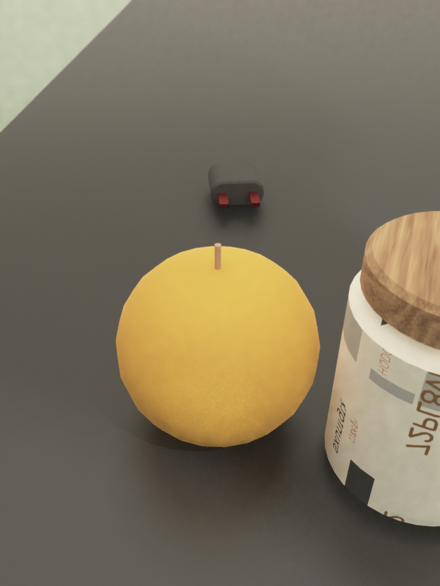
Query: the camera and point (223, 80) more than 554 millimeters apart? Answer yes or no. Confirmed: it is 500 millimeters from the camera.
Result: no
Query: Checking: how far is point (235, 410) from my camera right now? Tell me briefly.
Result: Point (235, 410) has a depth from the camera of 155 millimeters.
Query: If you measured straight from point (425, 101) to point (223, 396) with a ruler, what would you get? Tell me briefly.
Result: The segment joining point (425, 101) and point (223, 396) has a length of 392 millimeters.
